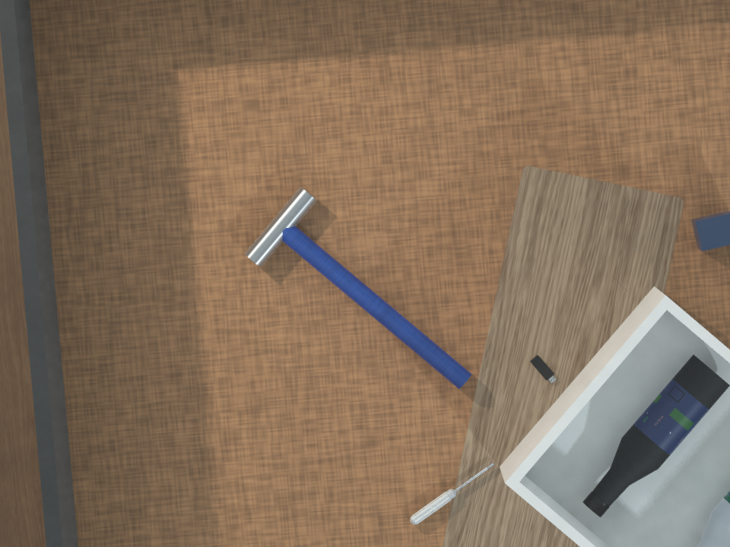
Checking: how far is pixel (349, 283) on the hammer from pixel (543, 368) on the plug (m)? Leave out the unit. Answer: 0.27
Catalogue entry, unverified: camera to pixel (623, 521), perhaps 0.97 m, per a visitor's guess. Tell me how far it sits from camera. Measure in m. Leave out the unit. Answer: 4.31
